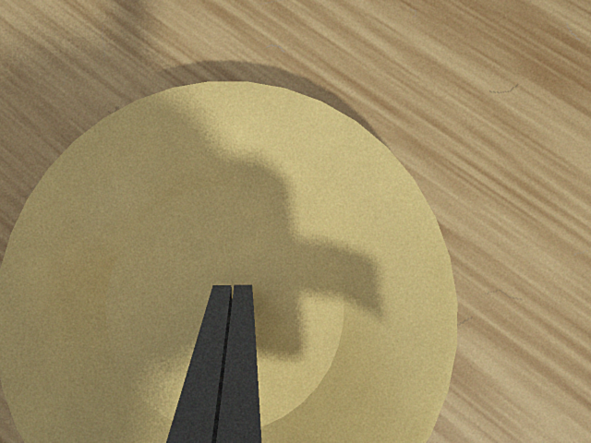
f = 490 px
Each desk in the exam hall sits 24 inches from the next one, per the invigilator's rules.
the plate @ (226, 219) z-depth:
7 inches
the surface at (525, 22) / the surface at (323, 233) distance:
4 inches
